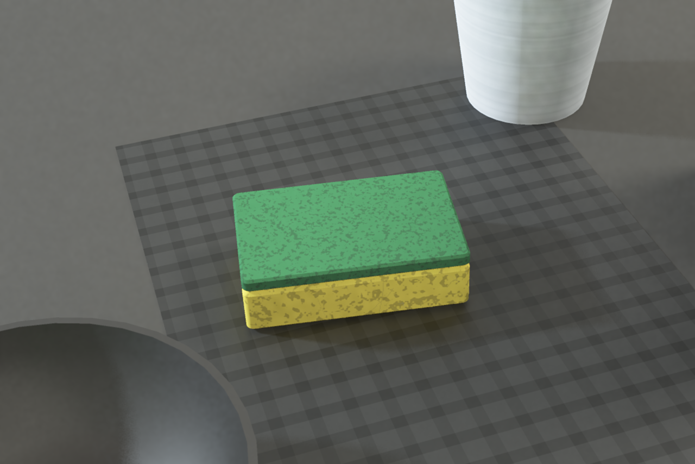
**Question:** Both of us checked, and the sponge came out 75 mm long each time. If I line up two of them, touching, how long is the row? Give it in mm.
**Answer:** 150 mm

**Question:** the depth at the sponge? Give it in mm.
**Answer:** approx. 375 mm

